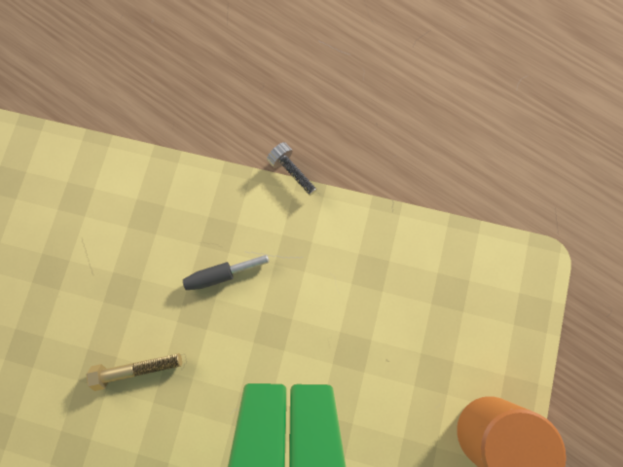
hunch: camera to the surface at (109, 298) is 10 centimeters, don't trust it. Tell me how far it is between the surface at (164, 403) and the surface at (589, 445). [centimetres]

About 18 cm.

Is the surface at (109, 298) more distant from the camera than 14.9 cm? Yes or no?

Yes.

